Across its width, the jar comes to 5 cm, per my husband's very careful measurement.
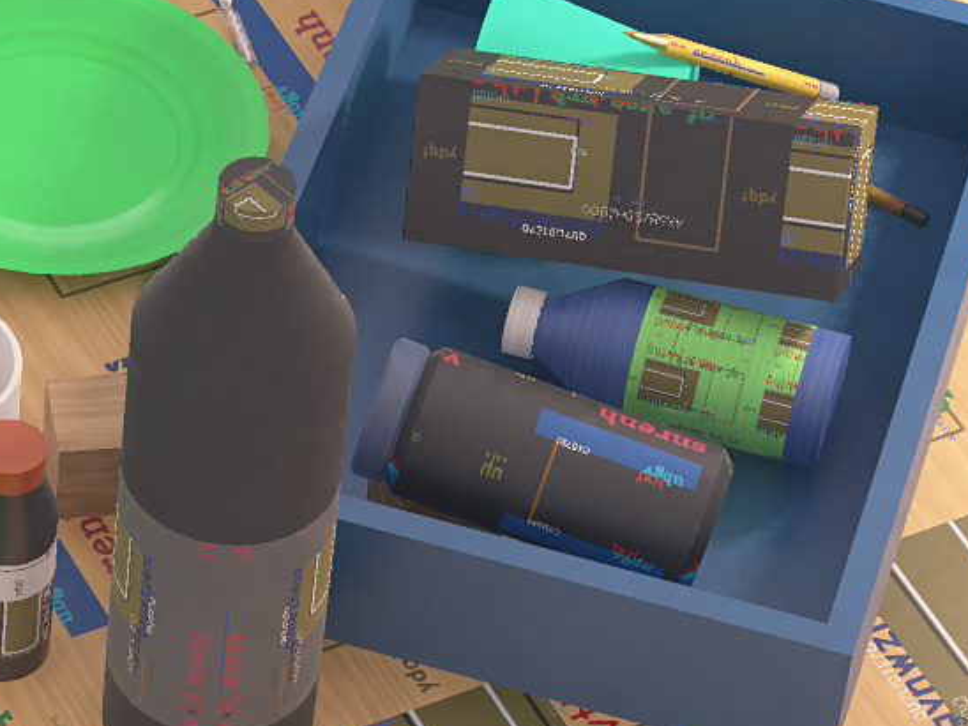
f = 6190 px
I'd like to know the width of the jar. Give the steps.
Actual span = 5.0 cm, as given
So the width is 5.0 cm.
